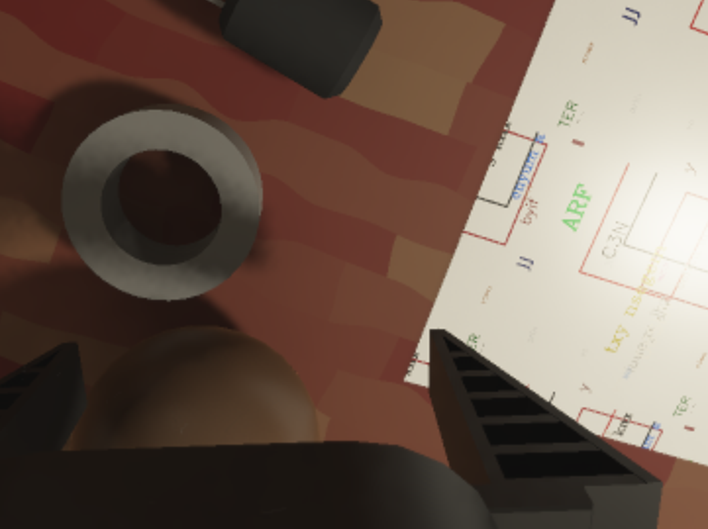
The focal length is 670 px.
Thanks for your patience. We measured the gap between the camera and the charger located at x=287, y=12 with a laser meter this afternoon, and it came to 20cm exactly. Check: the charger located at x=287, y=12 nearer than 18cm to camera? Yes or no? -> No.
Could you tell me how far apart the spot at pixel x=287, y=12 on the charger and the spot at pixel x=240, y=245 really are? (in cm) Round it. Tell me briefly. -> Straight line: 8cm.
